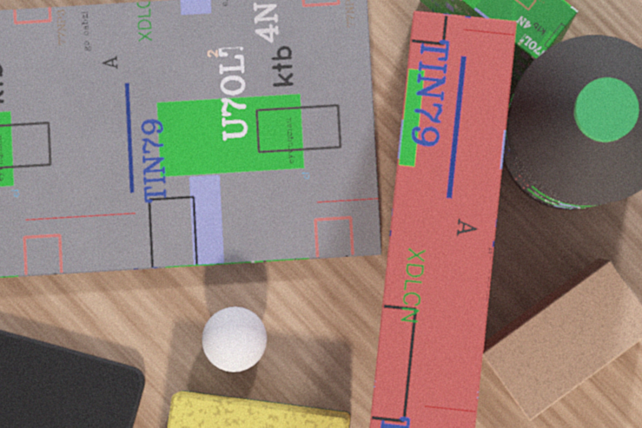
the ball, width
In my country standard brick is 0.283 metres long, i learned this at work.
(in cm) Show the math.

Depth: about 119.8 cm
Endpoints: (202, 339), (266, 339)
Span in the image = 266 - 202 = 64 px
Focal length: about 1950 px
Physical span = depth * span in the image / focal length = 119.8 * 64 / 1950 = 3.9 cm
